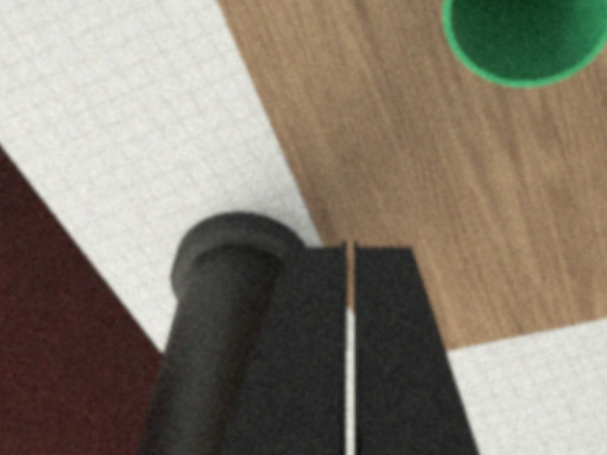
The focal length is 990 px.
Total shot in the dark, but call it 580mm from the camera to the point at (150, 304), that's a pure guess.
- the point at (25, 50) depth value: 564mm
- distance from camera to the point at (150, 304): 678mm
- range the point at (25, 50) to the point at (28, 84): 22mm
